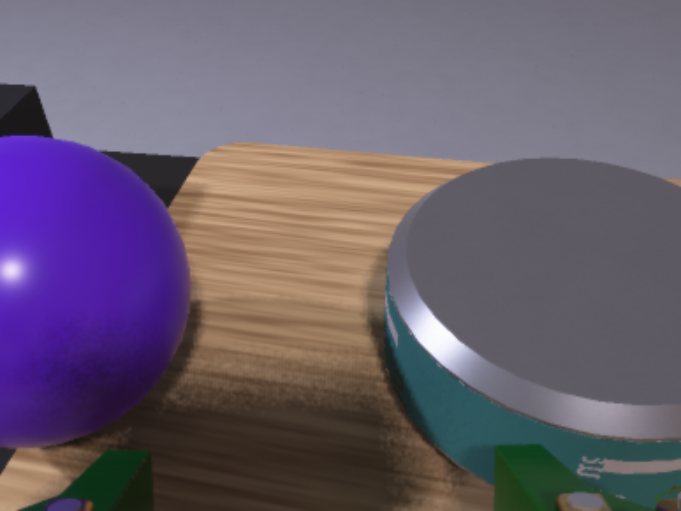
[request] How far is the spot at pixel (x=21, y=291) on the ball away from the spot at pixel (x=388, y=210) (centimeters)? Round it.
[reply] 13 centimeters
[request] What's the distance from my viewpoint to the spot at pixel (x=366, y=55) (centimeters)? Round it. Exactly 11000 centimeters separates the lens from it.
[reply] It looks closer to 183 centimeters, so I'd double-check that 11000 centimeters.
